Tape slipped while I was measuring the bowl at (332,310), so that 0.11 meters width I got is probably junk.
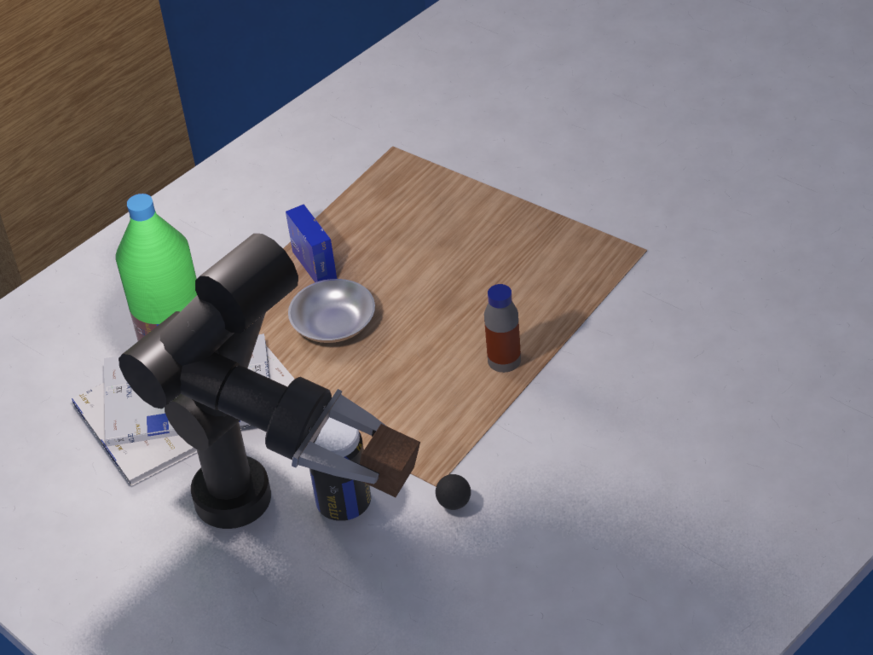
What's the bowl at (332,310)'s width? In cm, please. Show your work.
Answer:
Distance ≈ 243.1 cm
Edge pixels: (288, 310), (373, 310)
Size in the image = 373 - 288 = 85 px
Focal length ≈ 1840 px
Actual size = distance * size in the image / focal length = 243.1 * 85 / 1840 = 11.2 cm
